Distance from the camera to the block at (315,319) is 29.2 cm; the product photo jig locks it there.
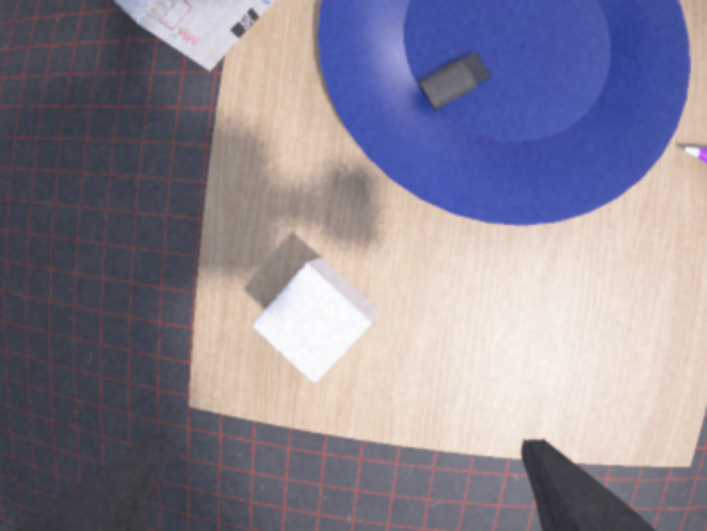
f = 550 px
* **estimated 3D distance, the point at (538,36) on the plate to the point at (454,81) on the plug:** 6.5 cm.
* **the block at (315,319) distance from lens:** 29.2 cm.
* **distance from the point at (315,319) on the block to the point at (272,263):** 6.5 cm.
